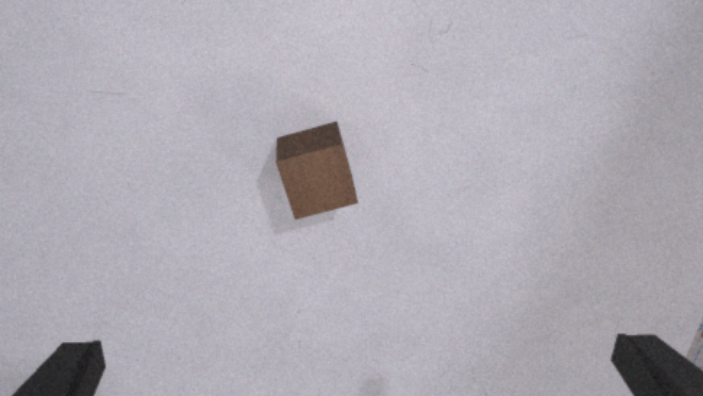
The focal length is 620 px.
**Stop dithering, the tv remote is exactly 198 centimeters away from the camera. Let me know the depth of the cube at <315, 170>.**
About 21.3 centimeters.

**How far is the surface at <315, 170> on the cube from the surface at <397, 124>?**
About 4 centimeters, straight-line.

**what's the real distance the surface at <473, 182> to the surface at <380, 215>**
Roughly 3.9 centimeters in a straight line.

